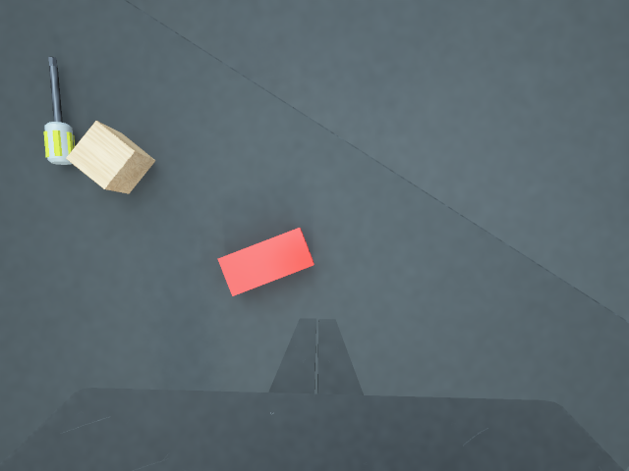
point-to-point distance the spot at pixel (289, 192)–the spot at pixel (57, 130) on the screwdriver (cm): 25.1
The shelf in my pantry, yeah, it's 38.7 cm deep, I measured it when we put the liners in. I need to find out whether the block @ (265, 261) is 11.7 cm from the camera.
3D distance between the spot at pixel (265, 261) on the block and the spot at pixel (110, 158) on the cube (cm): 18.4
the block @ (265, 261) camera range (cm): 36.6
